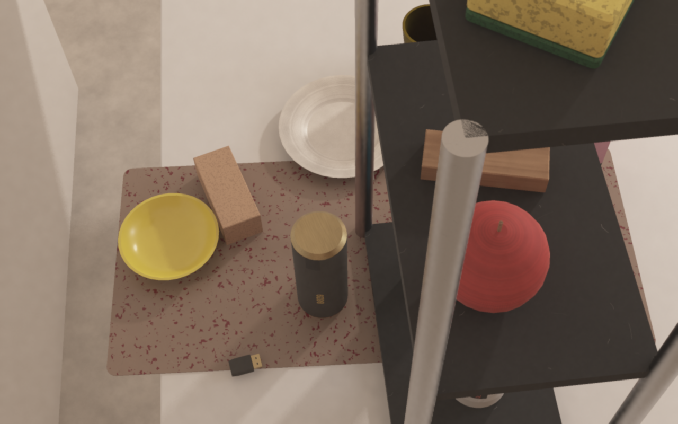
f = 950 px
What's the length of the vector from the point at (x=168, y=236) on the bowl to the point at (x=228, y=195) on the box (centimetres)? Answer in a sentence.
The direct distance between the point at (x=168, y=236) on the bowl and the point at (x=228, y=195) on the box works out to 8.1 centimetres.

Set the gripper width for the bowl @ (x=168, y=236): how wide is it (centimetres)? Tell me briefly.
Width-wise, the bowl @ (x=168, y=236) comes in at 10.7 centimetres.

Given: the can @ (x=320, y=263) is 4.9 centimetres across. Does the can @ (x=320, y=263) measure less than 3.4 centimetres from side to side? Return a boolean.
False

